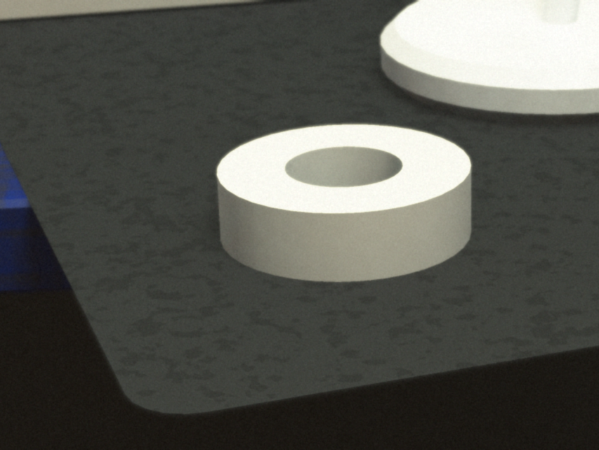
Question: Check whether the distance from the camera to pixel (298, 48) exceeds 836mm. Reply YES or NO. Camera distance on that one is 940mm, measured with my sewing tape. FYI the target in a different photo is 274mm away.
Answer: YES.

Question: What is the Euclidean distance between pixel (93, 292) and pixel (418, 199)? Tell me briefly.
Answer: Straight line: 115mm.

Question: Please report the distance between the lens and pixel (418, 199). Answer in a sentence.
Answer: That's 684mm.

